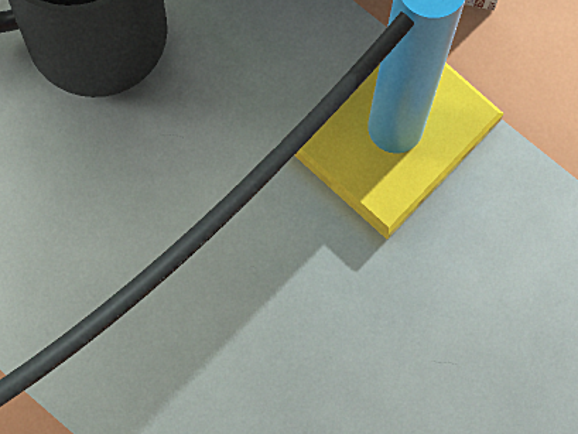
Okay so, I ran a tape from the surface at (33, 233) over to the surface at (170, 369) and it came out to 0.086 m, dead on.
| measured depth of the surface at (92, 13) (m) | 0.665 |
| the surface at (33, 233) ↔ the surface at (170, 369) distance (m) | 0.086 |
